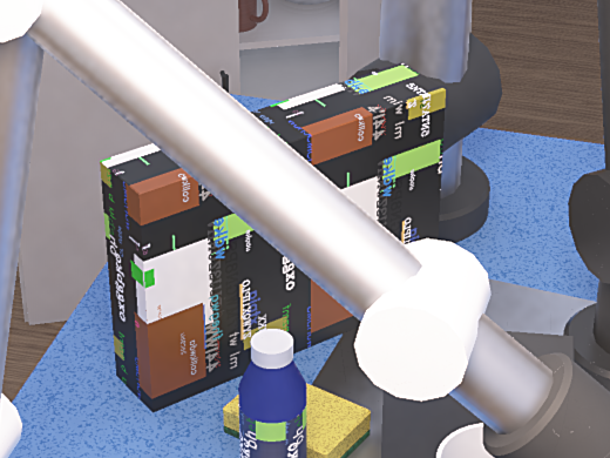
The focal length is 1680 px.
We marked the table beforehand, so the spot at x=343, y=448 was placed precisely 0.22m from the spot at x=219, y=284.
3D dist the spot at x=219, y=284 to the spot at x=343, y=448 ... 0.22m
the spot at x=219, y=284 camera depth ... 1.809m
